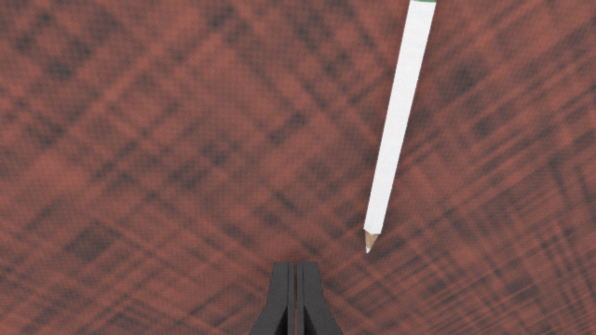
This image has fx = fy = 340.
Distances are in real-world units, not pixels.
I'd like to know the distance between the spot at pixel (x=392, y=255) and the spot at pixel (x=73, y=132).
0.124 m
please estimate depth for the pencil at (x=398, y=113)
0.102 m
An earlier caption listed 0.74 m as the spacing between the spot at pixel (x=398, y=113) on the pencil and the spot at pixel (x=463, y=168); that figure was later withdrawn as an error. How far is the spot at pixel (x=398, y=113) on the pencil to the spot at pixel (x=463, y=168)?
0.043 m
